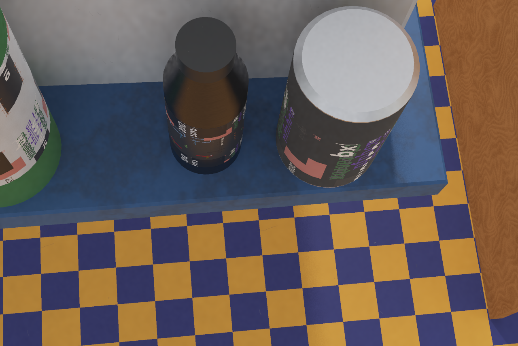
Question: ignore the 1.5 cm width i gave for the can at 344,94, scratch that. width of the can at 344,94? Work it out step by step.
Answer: Depth ≈ 43.3 cm
Opposite edges: (289, 70), (395, 123)
Span in pixels = √((395 − 289)² + (123 − 70)²) = 119 px
Focal length ≈ 820 px
Real span = depth × span in pixels / focal length = 43.3 × 119 / 820 = 6.3 cm
